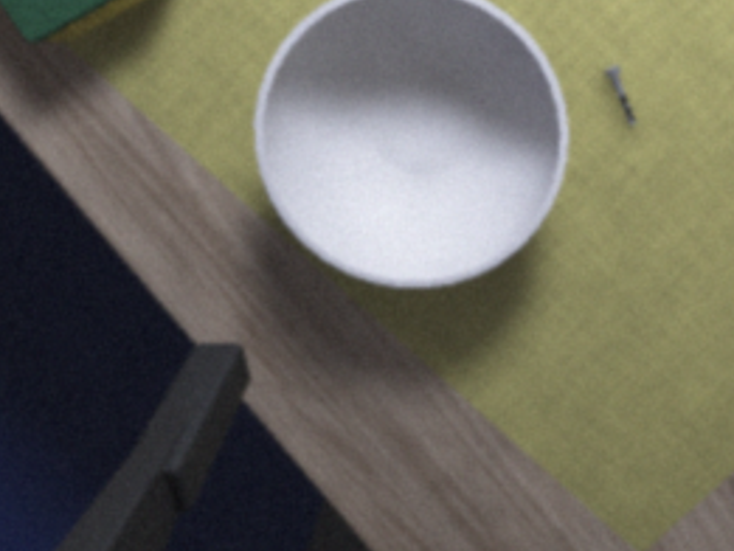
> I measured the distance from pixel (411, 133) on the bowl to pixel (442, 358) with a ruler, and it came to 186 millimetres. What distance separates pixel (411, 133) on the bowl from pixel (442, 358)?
186 millimetres
